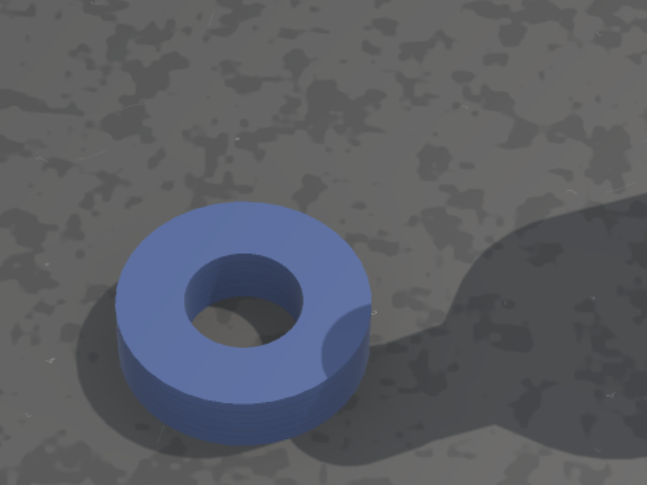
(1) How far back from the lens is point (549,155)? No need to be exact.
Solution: roughly 80 cm
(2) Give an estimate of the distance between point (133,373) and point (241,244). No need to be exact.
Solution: roughly 5 cm
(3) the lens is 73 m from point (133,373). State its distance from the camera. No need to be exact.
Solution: About 73 cm, going by the photo. Is 73 m a typo?
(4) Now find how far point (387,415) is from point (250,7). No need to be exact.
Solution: roughly 16 cm
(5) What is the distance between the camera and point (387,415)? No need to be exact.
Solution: roughly 74 cm
